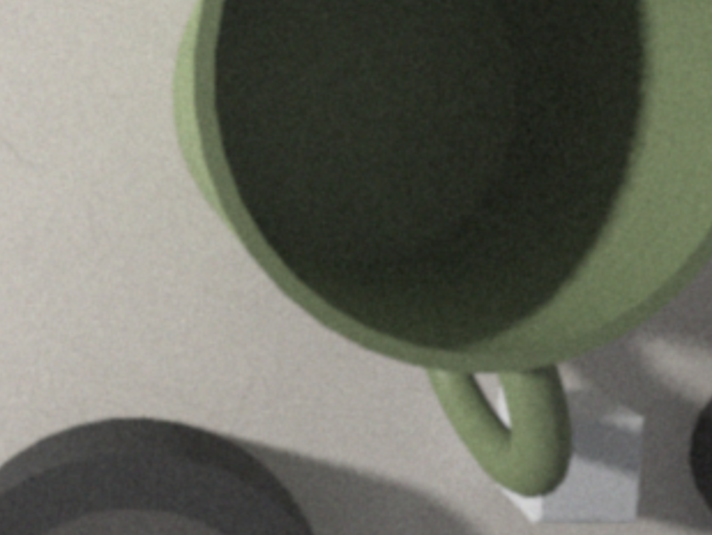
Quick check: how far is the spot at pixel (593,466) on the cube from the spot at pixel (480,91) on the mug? I'd say 9.2 cm.
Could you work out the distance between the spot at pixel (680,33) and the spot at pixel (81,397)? Close to 15.5 cm.
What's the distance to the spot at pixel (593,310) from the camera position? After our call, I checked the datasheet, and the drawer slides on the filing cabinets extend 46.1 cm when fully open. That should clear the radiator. The camera is 15.3 cm from the spot at pixel (593,310).
